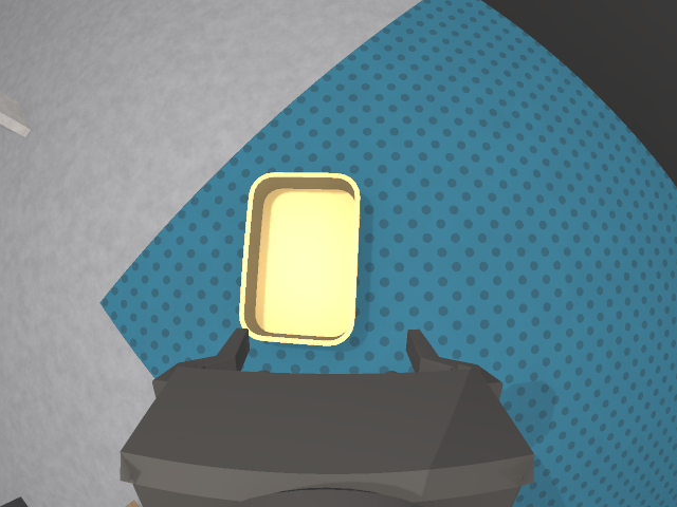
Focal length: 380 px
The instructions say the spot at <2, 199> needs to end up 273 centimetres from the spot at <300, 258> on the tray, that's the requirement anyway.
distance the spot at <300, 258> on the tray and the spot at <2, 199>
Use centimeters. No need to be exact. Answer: 205 centimetres
